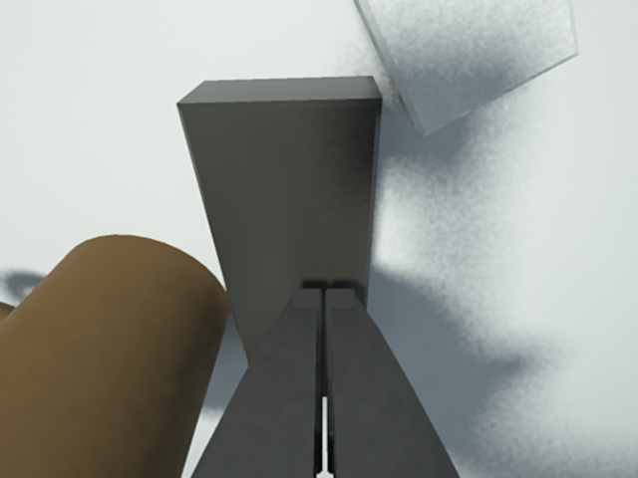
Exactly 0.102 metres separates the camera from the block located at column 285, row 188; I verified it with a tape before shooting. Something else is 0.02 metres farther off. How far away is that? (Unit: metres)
That would be 0.122 metres.
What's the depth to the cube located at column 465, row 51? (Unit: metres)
The camera is 0.073 metres from the cube located at column 465, row 51.
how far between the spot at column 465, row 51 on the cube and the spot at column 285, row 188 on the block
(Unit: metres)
Straight line: 0.056 metres.
